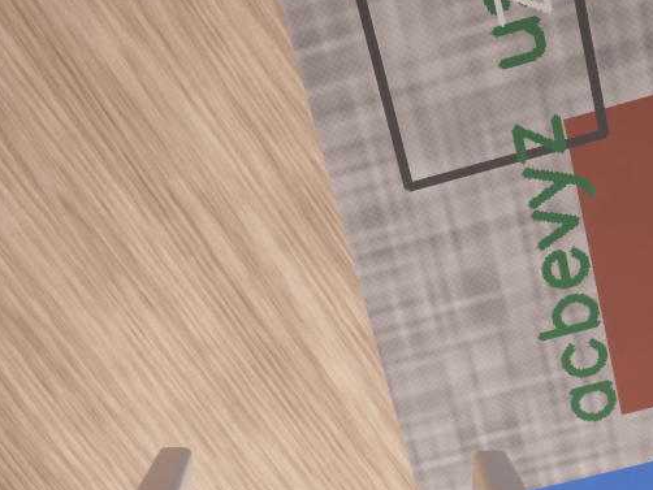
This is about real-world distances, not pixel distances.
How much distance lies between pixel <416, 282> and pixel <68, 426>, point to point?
14.7 centimetres
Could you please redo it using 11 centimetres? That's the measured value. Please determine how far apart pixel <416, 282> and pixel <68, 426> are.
11 centimetres
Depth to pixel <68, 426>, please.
21.3 centimetres
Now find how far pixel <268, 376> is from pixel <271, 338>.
1.2 centimetres
